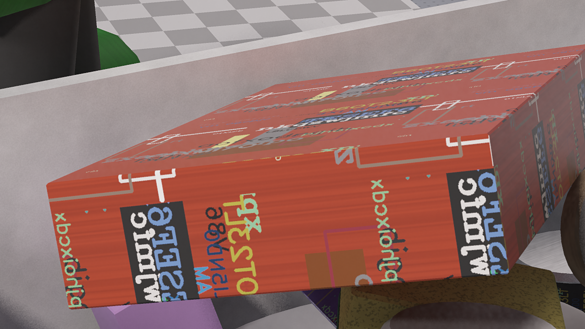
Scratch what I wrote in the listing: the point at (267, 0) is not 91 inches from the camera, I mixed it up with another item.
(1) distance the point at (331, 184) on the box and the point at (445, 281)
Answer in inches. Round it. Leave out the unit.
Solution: 6
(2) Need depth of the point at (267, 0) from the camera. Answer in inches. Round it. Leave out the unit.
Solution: 68
